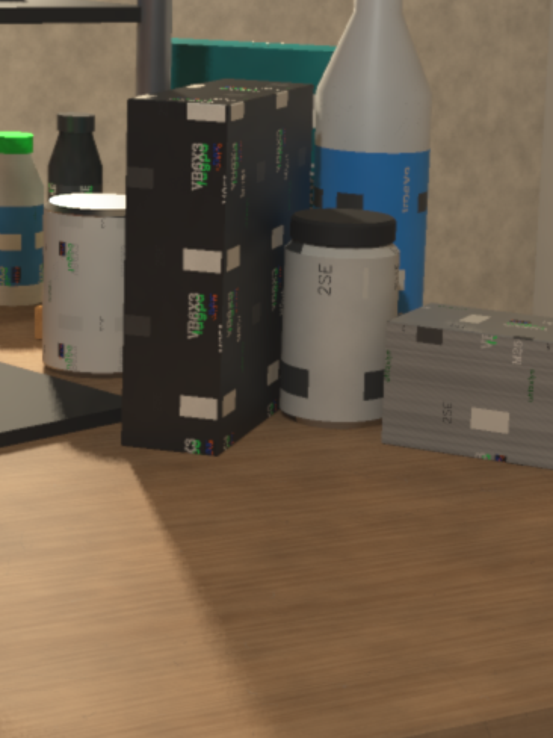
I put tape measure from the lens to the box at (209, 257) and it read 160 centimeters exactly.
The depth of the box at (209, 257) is 160 centimeters.
